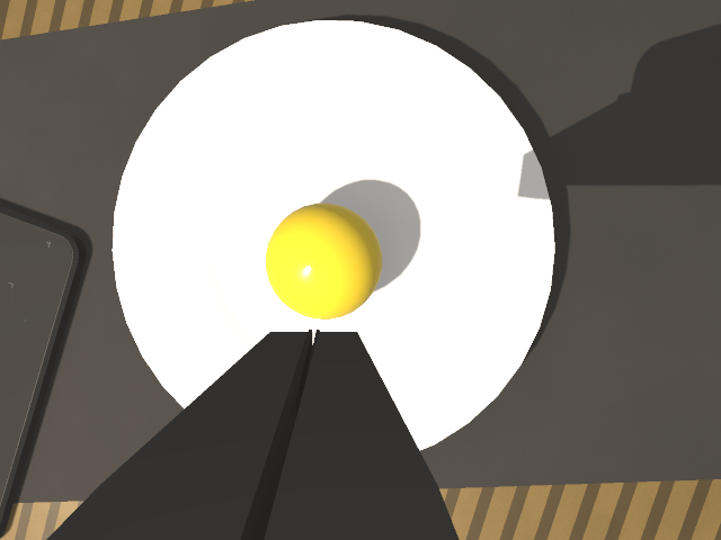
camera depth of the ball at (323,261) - 174 mm.
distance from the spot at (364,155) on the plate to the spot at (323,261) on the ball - 60 mm.
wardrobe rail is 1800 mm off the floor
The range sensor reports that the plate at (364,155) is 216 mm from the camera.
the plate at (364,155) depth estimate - 216 mm.
